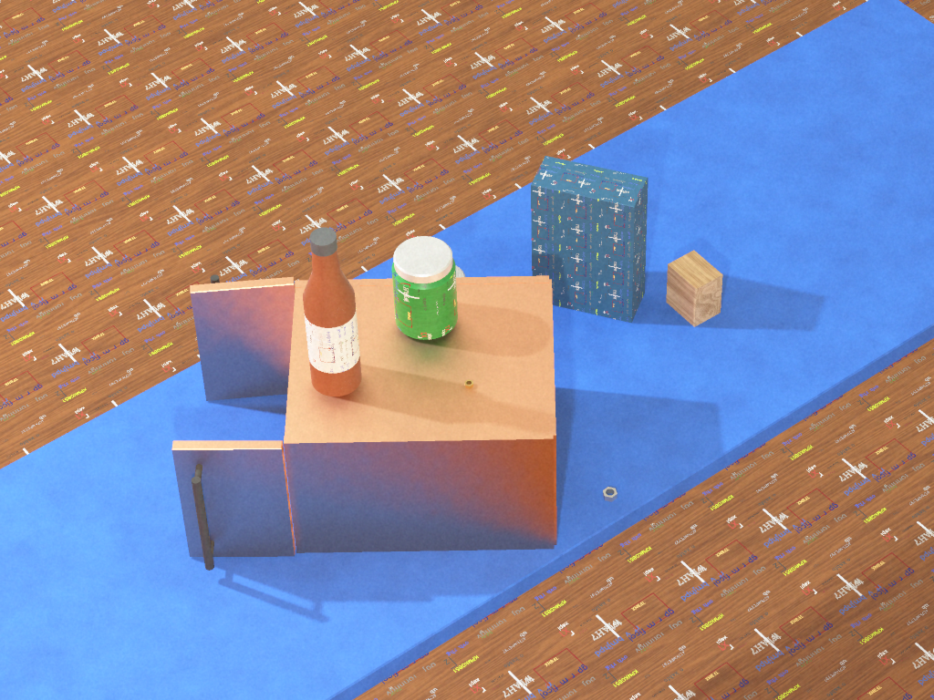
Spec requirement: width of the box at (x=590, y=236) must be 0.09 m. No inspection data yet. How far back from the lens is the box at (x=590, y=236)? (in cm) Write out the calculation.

Physical size ≈ 14.7 cm
Endpoints: (532, 237), (646, 240)
Size in the image = √((646 − 532)² + (240 − 237)²) = 114 px
Focal length ≈ 2550 px
Depth = focal length × physical size ÷ size in the image = 2550 × 14.7 ÷ 114 = 328.8 cm
